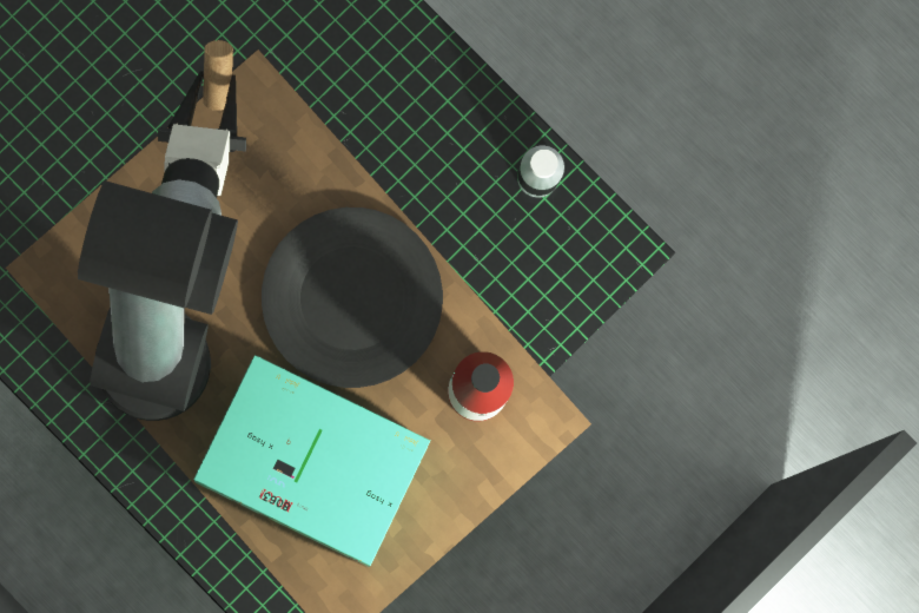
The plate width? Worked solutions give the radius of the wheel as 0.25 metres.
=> 0.2 metres
